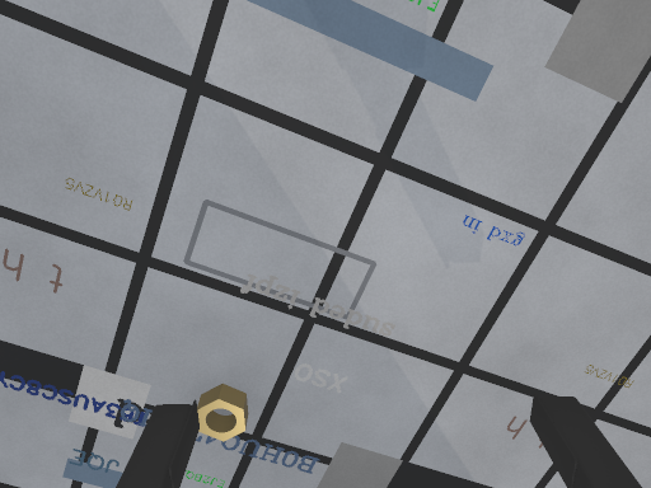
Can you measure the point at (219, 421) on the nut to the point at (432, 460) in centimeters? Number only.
8
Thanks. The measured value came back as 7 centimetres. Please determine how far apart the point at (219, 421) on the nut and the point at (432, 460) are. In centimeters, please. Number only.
7
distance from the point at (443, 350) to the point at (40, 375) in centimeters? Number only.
12
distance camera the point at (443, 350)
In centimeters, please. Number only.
15
